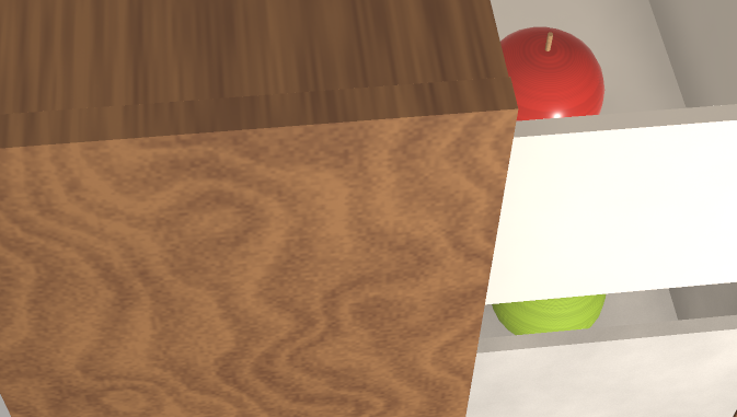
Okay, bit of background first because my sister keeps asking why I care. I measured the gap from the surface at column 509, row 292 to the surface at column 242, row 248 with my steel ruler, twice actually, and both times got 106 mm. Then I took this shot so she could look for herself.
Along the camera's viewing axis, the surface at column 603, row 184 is 362 mm out.
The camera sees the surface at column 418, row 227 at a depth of 339 mm.
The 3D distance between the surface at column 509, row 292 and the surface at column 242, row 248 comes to 106 mm.
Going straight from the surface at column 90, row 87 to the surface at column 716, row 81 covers 223 mm.
